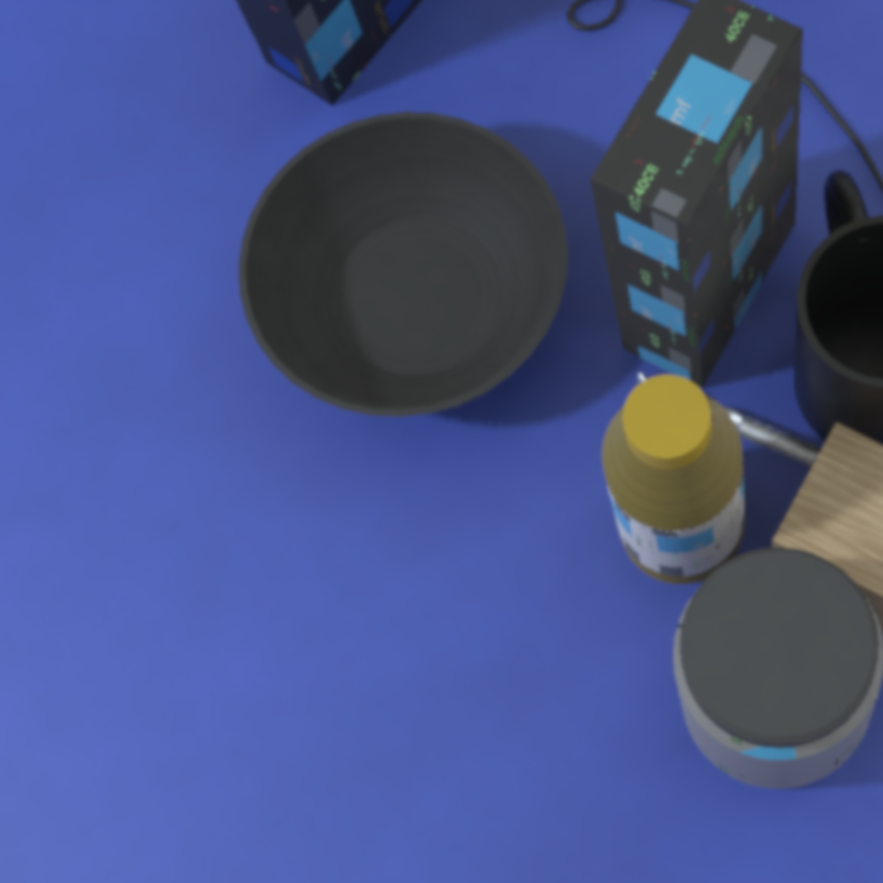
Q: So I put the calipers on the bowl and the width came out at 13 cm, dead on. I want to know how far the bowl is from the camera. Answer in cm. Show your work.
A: Physical size ≈ 13.0 cm (given)
Opposite edges: (238, 264), (566, 264)
Apparent size = 566 − 238 = 328 px
Focal length ≈ 1980 px
Distance from the camera = focal length × physical size / apparent size = 1980 × 13.0 / 328 = 78.5 cm
